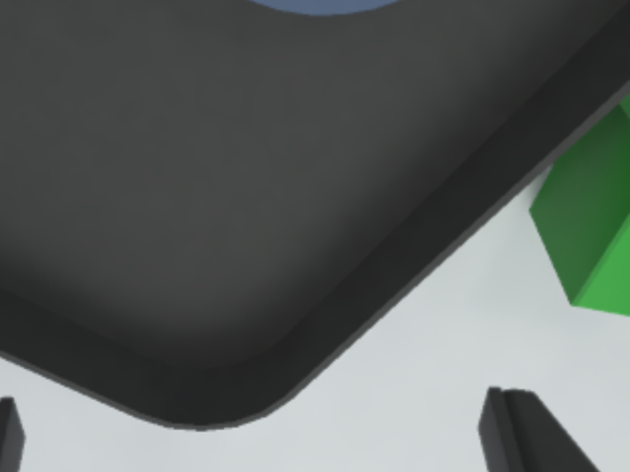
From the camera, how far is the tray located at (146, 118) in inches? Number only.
7
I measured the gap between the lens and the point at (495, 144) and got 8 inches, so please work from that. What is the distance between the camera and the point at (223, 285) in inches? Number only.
9
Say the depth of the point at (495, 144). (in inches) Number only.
8
